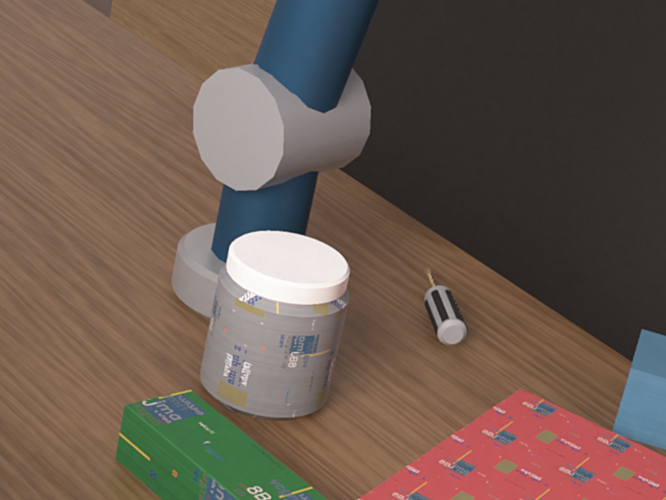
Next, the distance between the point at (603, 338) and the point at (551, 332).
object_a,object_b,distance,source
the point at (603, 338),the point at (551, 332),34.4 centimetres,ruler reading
34.4 centimetres
